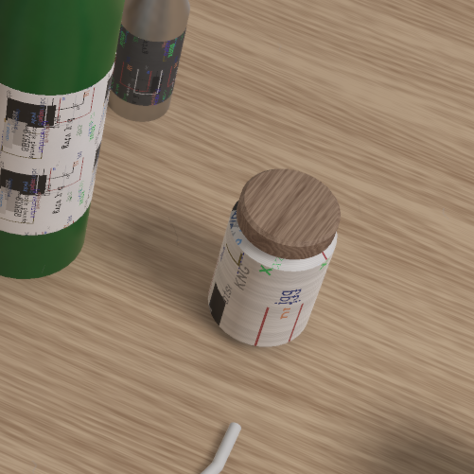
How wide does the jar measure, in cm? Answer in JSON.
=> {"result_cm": 5.9}
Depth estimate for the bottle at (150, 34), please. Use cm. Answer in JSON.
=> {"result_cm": 87.1}
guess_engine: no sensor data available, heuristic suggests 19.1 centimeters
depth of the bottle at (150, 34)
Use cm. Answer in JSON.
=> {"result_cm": 87.1}
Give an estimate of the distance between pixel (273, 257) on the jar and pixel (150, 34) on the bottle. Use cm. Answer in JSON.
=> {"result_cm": 18.4}
